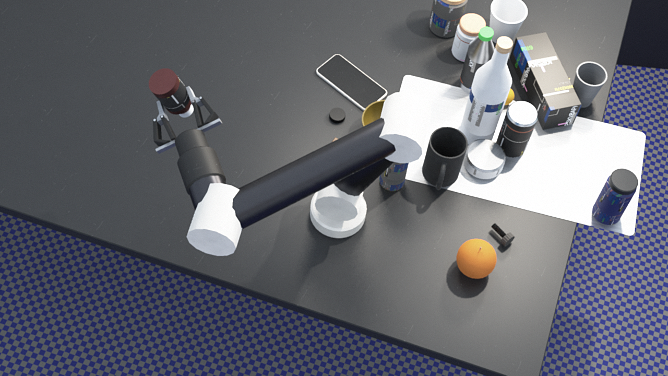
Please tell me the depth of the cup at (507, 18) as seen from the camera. 2.51 meters
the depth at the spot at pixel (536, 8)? 2.57 meters
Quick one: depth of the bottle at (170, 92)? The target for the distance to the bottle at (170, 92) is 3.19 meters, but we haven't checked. 1.95 meters
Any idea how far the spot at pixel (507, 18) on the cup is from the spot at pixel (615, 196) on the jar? 0.56 meters
